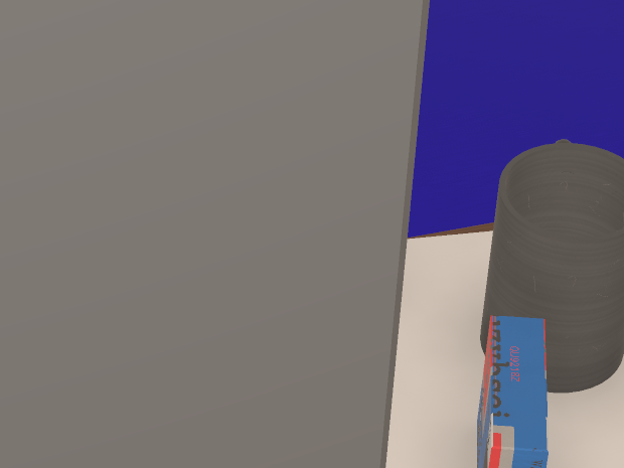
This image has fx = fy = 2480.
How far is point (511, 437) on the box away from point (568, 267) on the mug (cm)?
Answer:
10.9 cm
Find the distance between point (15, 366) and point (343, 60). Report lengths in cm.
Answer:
17.4 cm
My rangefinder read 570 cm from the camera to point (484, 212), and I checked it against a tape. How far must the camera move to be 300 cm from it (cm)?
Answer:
270 cm
